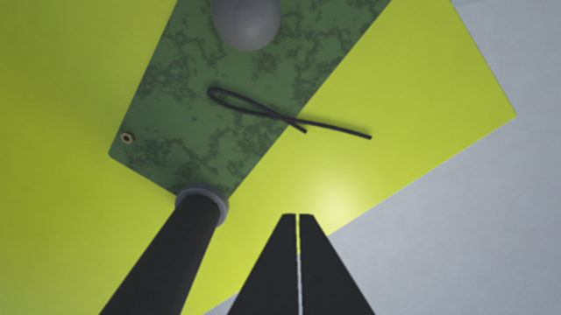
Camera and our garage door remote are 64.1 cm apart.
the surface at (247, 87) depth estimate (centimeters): 32.1
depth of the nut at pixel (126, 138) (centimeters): 36.3
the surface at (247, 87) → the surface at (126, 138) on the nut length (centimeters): 20.8
